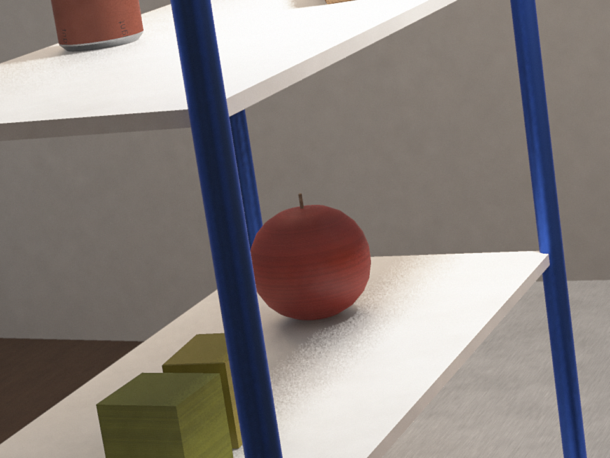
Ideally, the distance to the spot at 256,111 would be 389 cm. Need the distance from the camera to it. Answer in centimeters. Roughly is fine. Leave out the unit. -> 459
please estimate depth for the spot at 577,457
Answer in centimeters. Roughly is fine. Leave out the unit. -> 131
